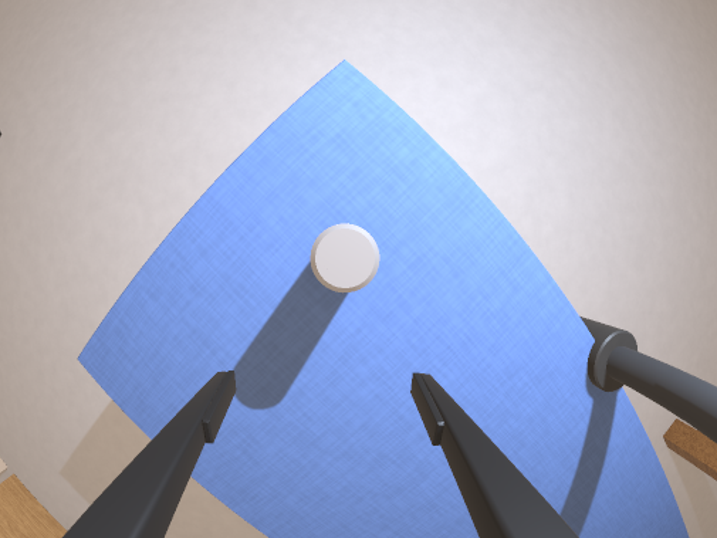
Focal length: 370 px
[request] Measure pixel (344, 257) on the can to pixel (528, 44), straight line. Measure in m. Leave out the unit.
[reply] 1.558
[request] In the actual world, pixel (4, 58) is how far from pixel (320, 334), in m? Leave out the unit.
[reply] 2.369
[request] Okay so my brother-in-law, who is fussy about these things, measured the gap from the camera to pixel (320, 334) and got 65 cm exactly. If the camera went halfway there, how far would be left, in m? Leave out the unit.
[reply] 0.325
